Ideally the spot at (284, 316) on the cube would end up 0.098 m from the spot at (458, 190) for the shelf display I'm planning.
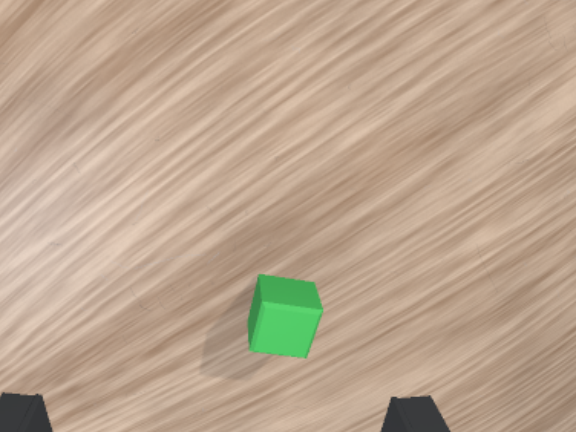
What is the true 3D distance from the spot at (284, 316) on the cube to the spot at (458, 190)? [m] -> roughly 0.087 m
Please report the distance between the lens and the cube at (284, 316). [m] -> roughly 0.158 m
